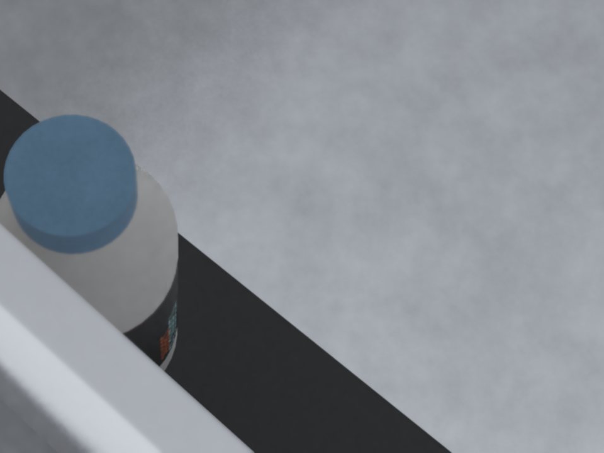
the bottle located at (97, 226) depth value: 10 inches
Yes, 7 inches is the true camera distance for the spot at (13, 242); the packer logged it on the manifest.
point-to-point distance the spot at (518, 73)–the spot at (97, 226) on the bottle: 42 inches
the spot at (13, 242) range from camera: 7 inches
